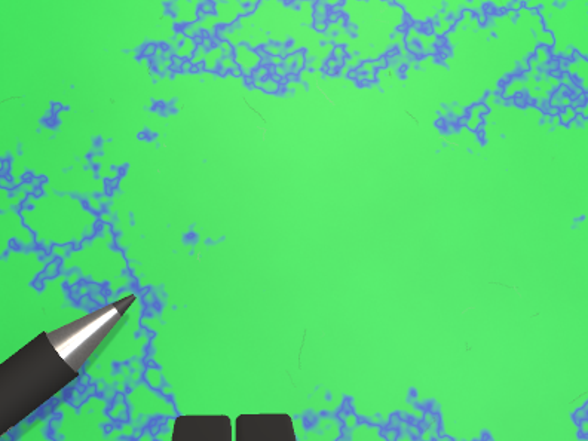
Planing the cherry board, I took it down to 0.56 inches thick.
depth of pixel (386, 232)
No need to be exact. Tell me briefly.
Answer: 10 inches from the camera.
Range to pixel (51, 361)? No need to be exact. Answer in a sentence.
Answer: The camera is 8 inches from pixel (51, 361).
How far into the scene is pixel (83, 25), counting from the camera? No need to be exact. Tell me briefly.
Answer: About 9 inches.
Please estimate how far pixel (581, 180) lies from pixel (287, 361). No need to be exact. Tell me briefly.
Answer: About 5 inches.
